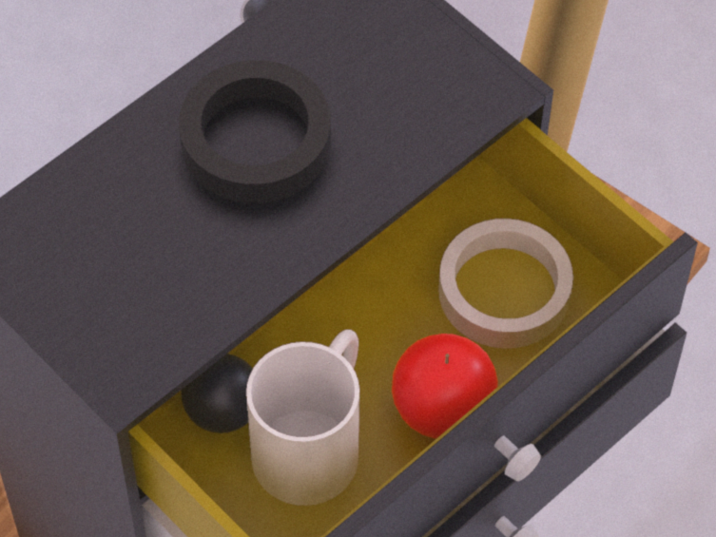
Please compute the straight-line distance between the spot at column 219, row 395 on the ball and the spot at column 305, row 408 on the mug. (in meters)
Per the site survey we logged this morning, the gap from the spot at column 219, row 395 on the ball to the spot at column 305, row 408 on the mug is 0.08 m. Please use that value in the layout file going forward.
0.08 m
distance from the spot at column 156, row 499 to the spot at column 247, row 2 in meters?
0.9 m
